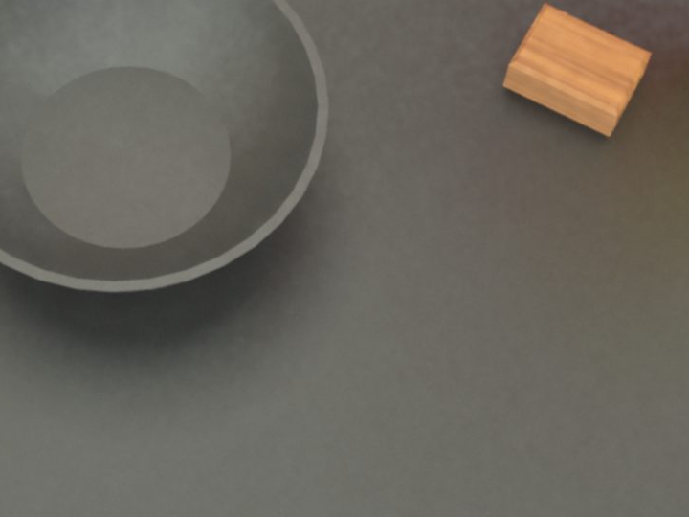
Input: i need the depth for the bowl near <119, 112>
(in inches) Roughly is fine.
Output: 20
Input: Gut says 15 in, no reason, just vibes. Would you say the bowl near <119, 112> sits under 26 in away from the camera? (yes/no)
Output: yes
